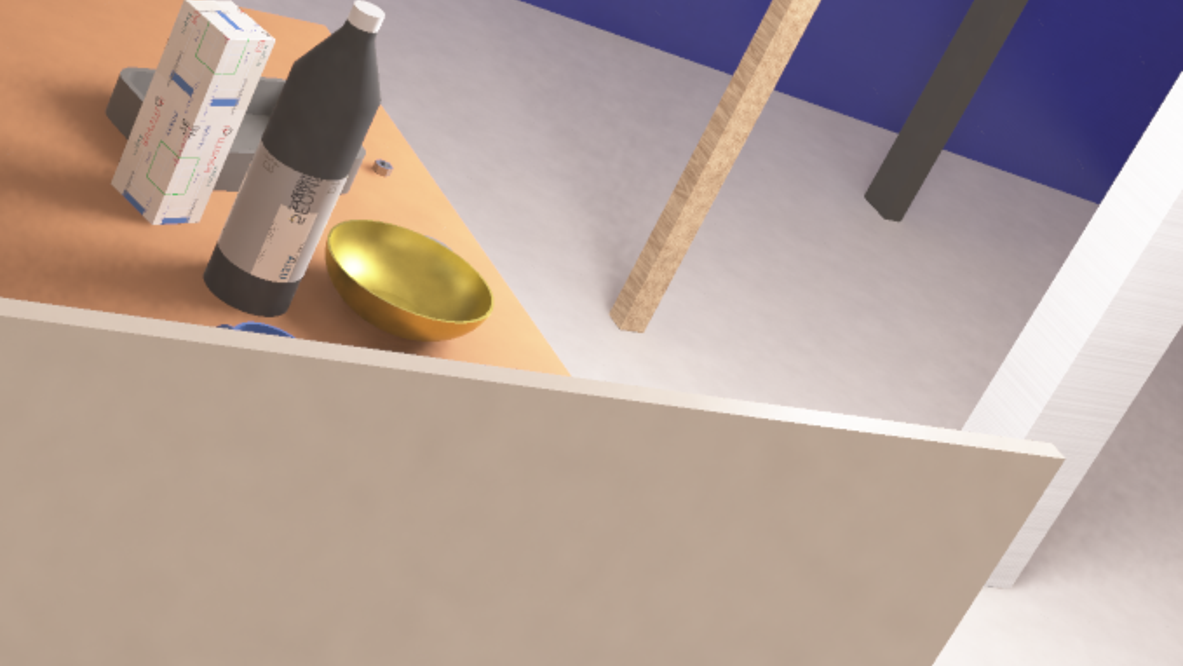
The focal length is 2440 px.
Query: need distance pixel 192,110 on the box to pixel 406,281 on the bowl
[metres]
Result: 0.3 m
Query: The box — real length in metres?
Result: 0.22 m
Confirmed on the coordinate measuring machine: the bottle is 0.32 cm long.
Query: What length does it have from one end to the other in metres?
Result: About 0.32 m, going by the photo. Is 0.32 cm a typo?
